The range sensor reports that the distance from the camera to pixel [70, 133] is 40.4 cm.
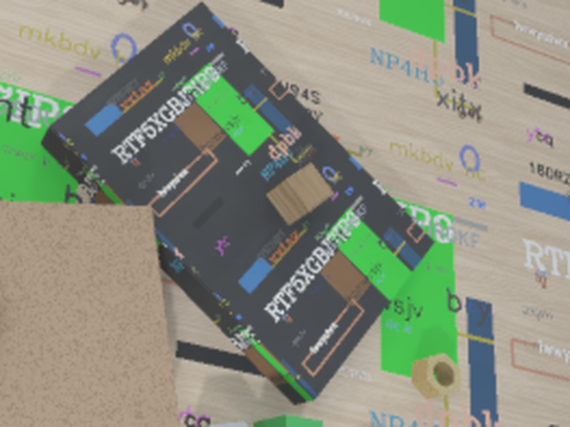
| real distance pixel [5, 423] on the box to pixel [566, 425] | 40.5 cm |
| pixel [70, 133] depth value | 40.4 cm |
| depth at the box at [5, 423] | 29.2 cm |
